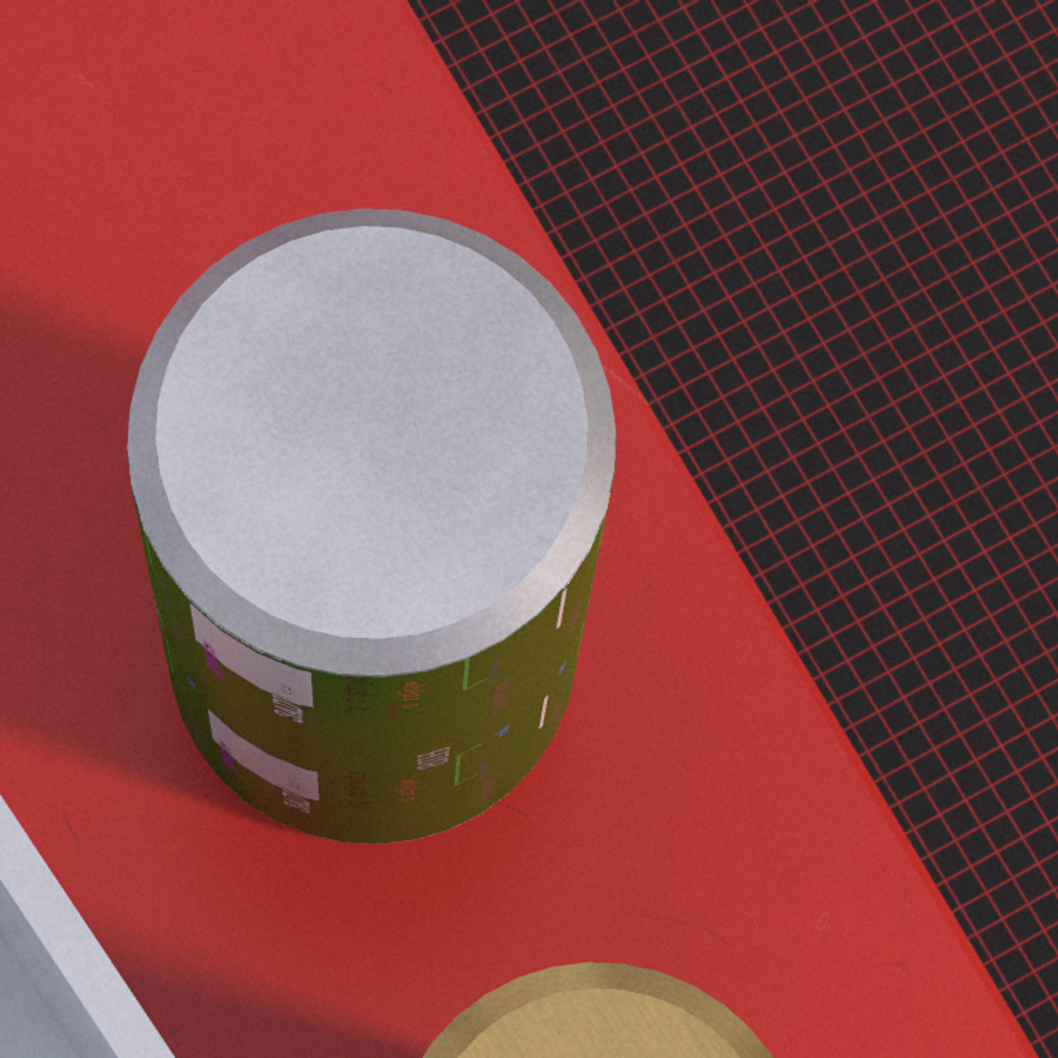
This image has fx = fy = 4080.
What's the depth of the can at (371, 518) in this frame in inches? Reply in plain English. 21.4 inches, roughly.
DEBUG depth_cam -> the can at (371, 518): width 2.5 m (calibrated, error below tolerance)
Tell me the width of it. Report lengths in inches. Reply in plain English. Roughly 2.5 inches. The 2.5 m figure must have the wrong number or unit.
